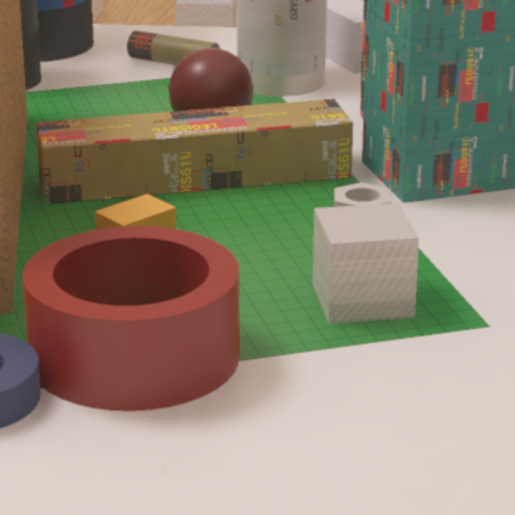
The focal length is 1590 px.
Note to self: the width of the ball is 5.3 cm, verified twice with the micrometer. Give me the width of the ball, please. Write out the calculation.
Real size ≈ 5.3 cm (from the question)
There's nothing to calculate: the width is 5.3 cm.
